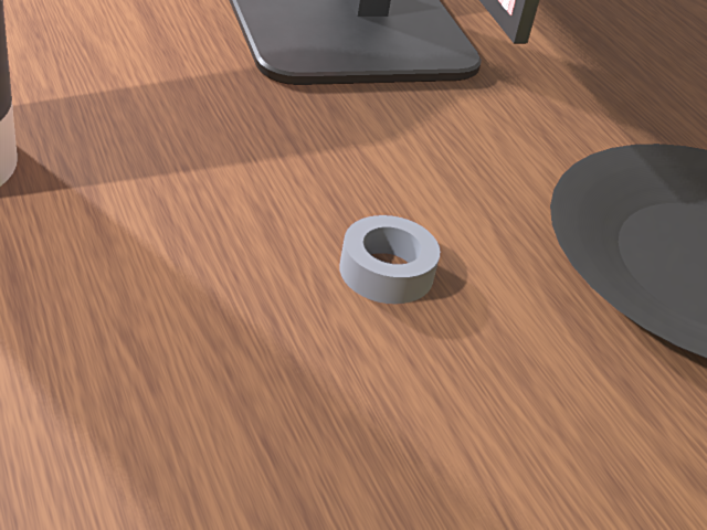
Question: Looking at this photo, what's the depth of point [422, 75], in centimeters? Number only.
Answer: 71.8

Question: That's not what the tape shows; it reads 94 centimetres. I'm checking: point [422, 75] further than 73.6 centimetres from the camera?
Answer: yes

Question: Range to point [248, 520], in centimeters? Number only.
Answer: 54.9

